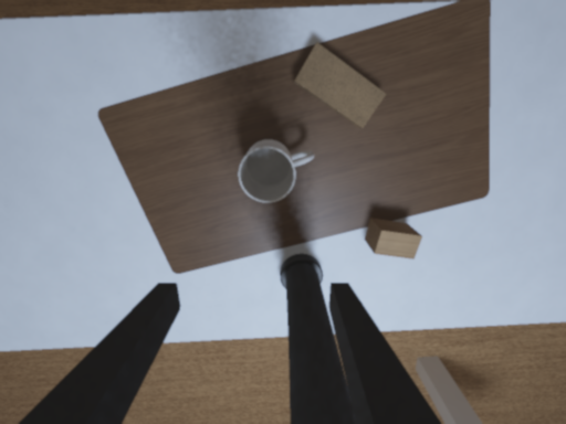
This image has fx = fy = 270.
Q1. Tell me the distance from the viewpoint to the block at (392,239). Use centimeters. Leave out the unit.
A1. 48.6

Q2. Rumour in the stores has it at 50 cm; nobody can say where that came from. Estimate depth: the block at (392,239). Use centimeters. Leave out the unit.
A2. 48.6

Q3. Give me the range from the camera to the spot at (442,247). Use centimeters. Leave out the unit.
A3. 56.5

